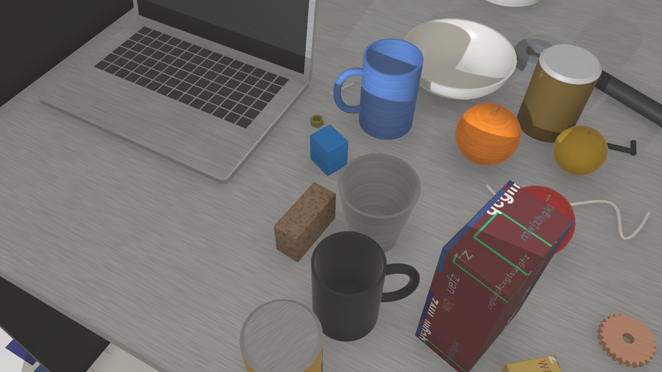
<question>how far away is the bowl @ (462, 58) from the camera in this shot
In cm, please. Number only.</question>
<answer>83.4</answer>
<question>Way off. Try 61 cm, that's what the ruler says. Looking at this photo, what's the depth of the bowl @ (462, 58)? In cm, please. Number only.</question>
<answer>61</answer>
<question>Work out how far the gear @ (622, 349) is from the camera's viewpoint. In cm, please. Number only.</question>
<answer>39.9</answer>
